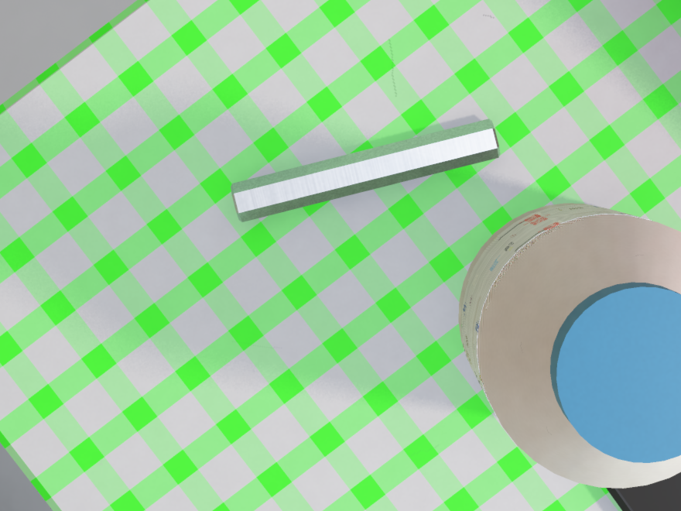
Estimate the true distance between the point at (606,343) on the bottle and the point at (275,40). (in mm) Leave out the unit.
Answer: 161
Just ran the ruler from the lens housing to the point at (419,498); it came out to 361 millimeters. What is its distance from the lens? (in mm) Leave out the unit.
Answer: 361
